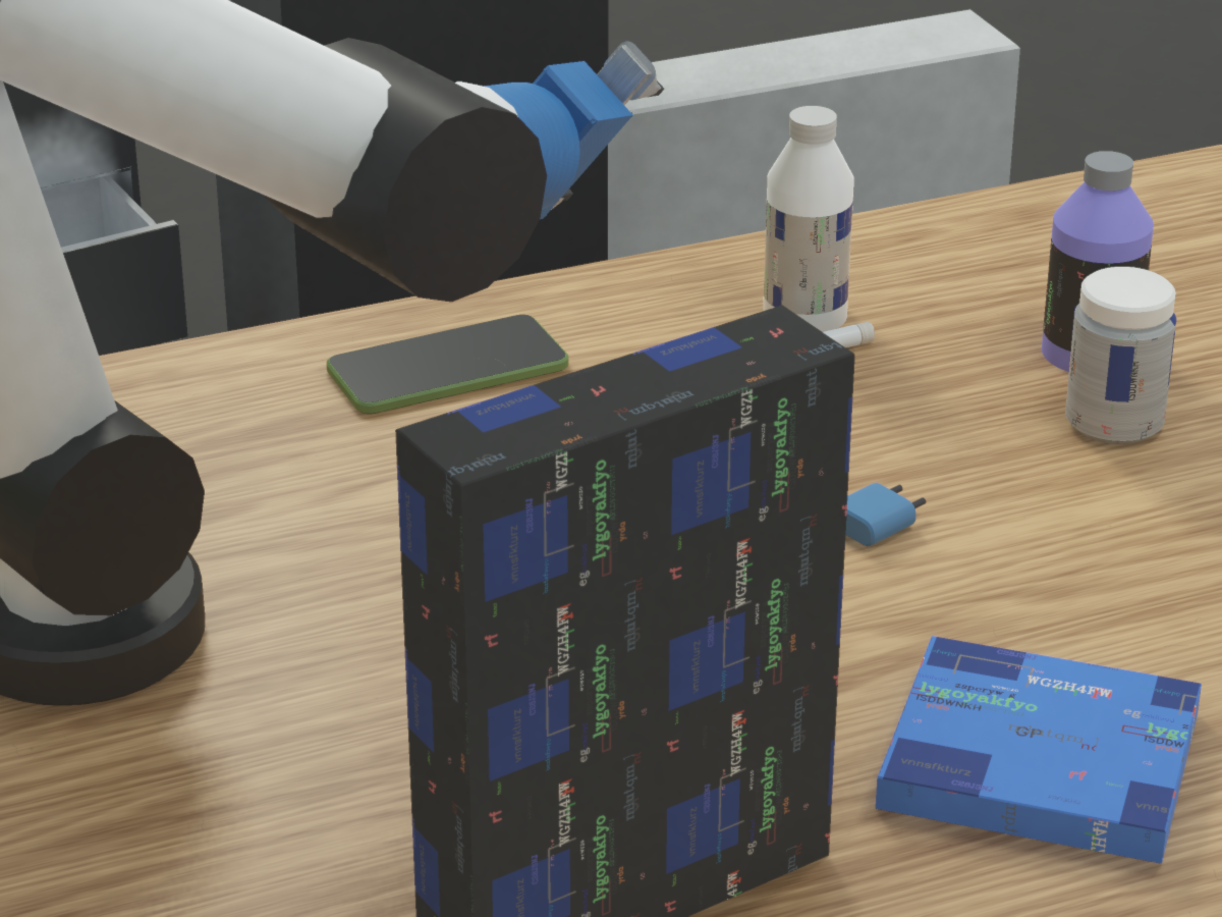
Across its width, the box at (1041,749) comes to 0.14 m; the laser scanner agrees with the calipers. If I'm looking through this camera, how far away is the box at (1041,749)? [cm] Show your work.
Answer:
Real size = 14.0 cm (given)
Endpoints: (899, 719), (1182, 773)
Apparent size = √((1182 - 899)² + (773 - 719)²) = 288 px
Focal length ≈ 2920 px
Distance = focal length × real size / apparent size = 2920 × 14.0 / 288 = 141.9 cm
